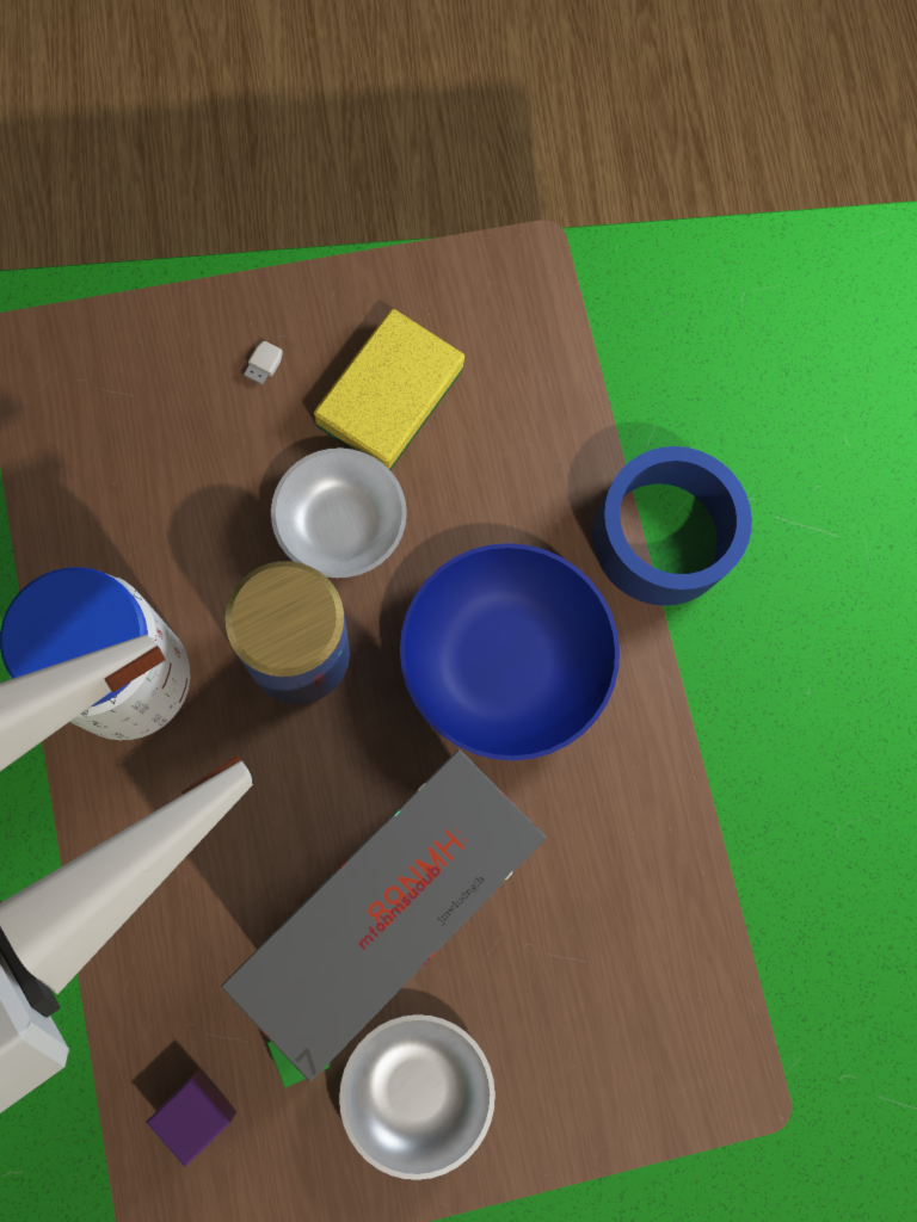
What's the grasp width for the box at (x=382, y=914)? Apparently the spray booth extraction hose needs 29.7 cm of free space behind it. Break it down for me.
Distance from the camera: about 56.9 cm
Endpoints: (337, 868), (428, 959)
Size in the image = sqrt((428 - 337)^2 + (959 - 868)^2) = 129 px
Focal length: about 1210 px
Actual size = distance from the camera * size in the image / focal length = 56.9 * 129 / 1210 = 6.1 cm
